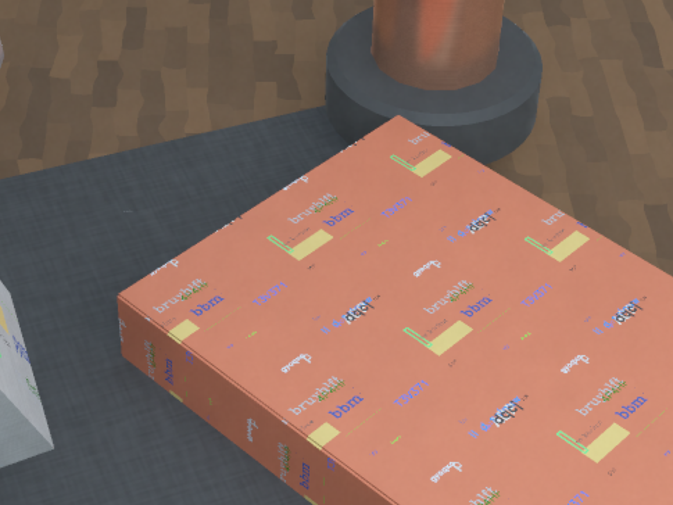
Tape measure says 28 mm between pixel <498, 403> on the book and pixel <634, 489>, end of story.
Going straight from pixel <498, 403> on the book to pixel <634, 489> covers 28 mm.
